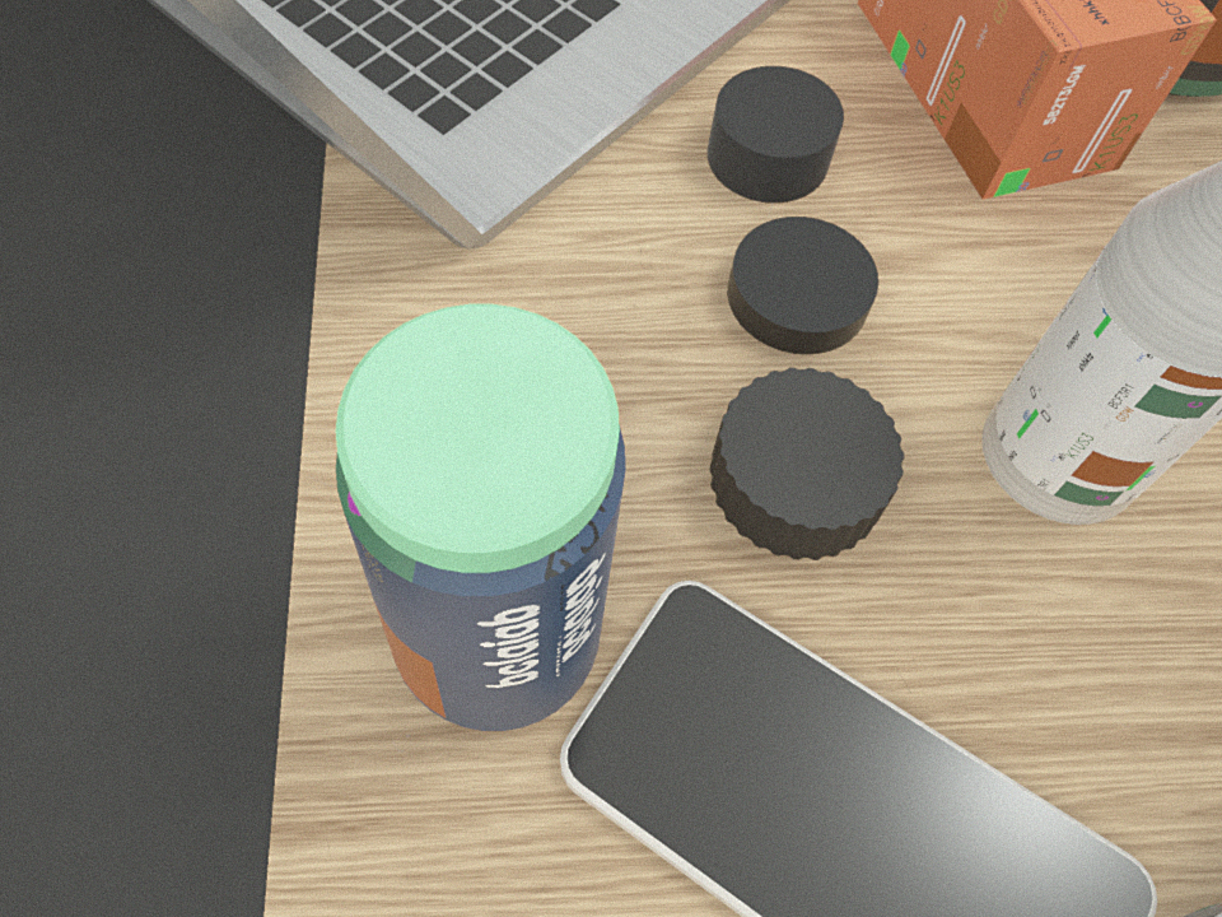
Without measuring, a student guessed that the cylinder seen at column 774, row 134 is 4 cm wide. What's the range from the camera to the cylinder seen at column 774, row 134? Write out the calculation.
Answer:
Actual size ≈ 4.9 cm
Opposite edges: (713, 119), (834, 149)
Apparent size = √((834 - 713)² + (149 - 119)²) = 125 px
Focal length ≈ 1120 px
Depth = focal length × actual size / apparent size = 1120 × 4.9 / 125 = 43.9 cm
